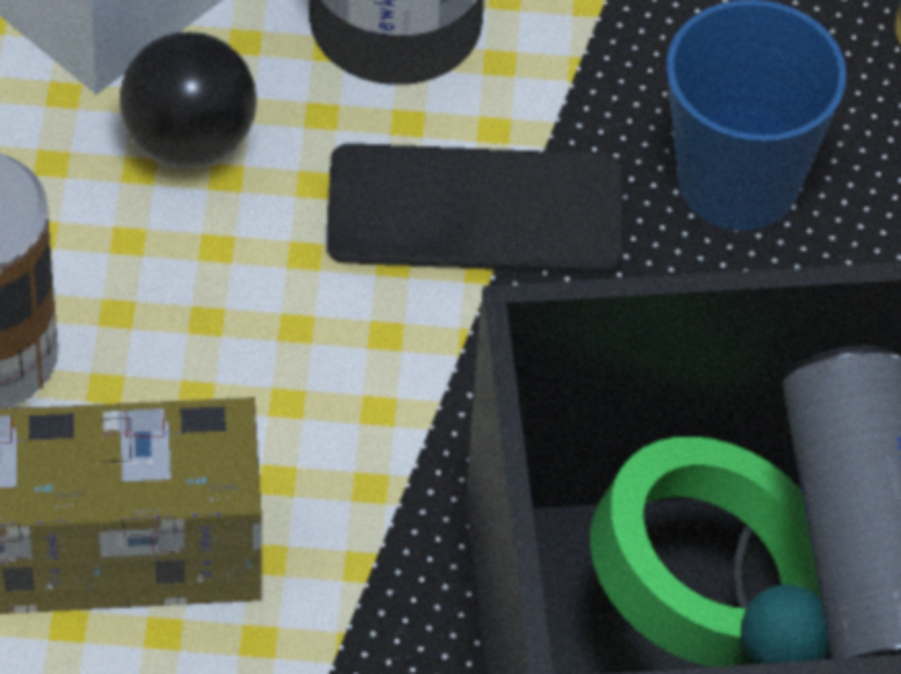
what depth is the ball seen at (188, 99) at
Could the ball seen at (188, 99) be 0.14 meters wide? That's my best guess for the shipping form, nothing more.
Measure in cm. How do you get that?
Real size ~ 6.5 cm
Opposite edges: (120, 99), (256, 99)
Size in pixels = 256 - 120 = 136 px
Focal length ~ 3900 px
Distance = focal length * real size / size in pixels = 3900 * 6.5 / 136 = 186.4 cm
